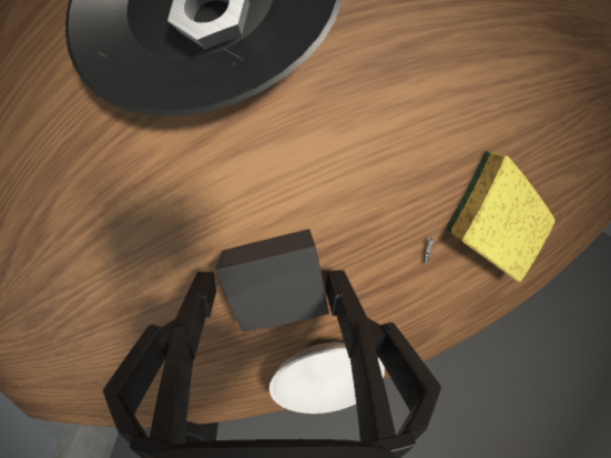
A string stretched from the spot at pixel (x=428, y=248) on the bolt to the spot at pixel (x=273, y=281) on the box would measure 12.1 cm.
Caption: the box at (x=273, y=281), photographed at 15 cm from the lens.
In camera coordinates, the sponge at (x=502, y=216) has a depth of 15.7 cm.
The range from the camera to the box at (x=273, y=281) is 15 cm.
